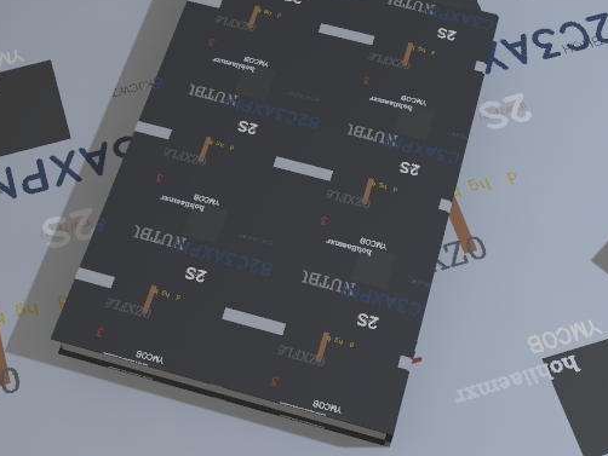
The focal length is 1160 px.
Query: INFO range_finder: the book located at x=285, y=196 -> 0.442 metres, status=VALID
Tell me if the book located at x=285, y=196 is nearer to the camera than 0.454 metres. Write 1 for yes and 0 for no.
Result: 1
